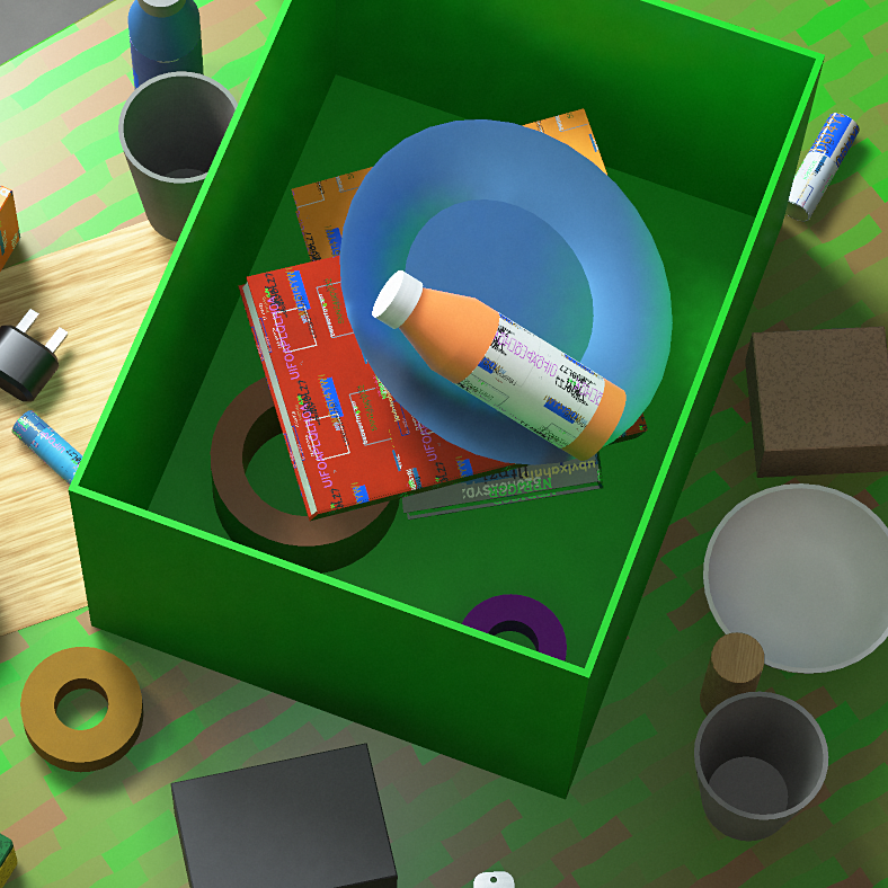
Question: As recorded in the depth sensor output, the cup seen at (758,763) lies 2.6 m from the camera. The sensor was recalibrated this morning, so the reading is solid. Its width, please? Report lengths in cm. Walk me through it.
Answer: Depth ≈ 260.0 cm (your figure)
Edges: (703, 807), (808, 713)
Apparent size = √((808 − 703)² + (807 − 713)²) = 141 px
Focal length ≈ 3840 px
Real size = depth × apparent size / focal length = 260.0 × 141 / 3840 = 9.5 cm
